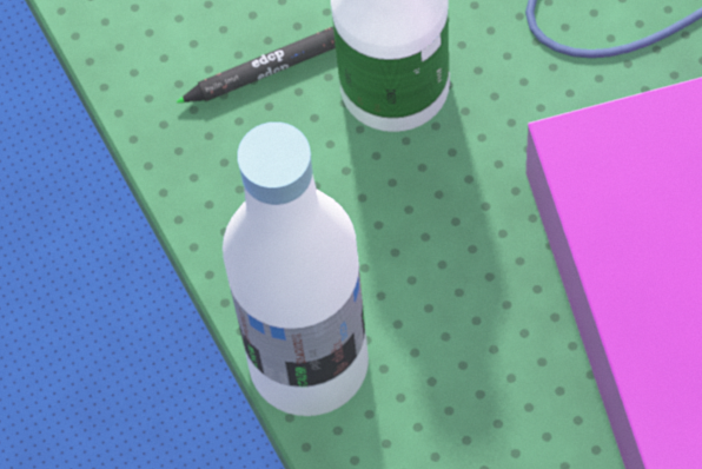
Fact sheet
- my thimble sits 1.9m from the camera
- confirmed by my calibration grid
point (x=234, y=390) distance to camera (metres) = 2.018
